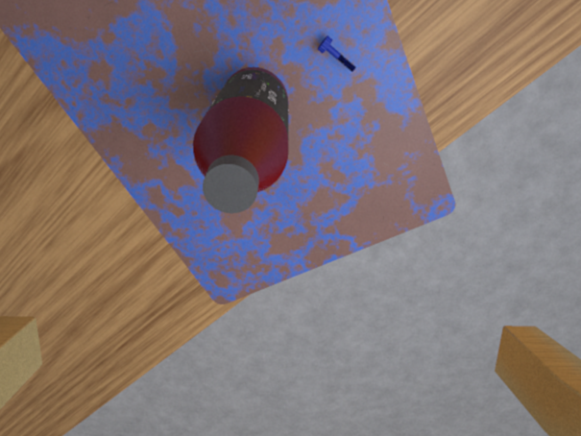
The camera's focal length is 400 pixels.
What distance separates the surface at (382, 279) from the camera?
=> Approx. 1493 millimetres.
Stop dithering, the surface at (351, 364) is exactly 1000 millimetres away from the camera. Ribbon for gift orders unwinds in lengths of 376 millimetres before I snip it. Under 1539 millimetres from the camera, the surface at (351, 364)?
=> Yes.
